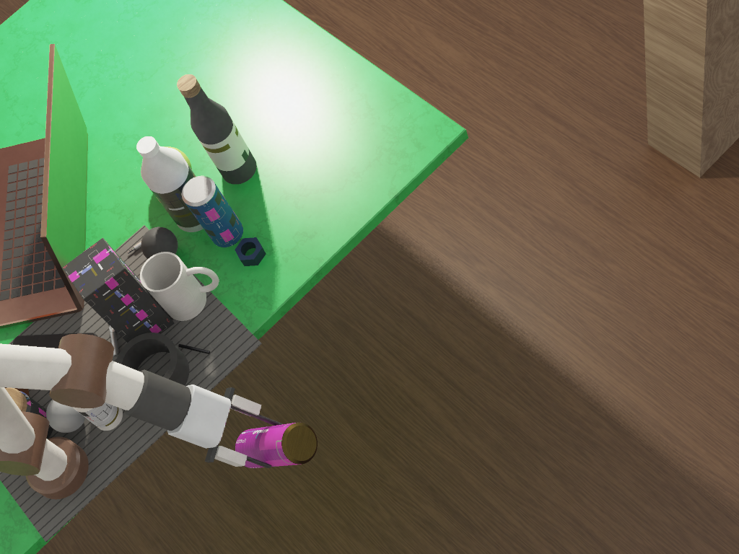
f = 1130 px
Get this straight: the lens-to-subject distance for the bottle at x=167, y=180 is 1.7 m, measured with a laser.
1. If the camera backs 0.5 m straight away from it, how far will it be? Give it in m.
2.2
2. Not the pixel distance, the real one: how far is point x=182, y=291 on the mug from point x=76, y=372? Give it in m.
0.36
